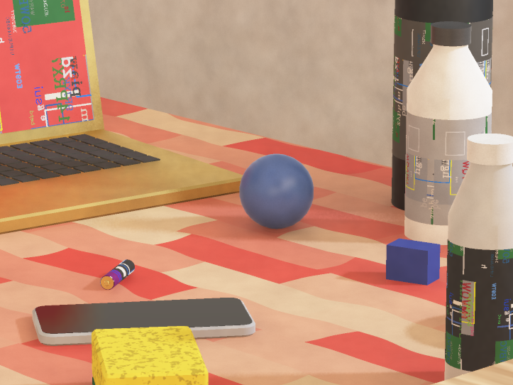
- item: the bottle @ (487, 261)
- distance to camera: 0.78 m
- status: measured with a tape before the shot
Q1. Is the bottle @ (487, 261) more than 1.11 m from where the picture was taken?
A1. no

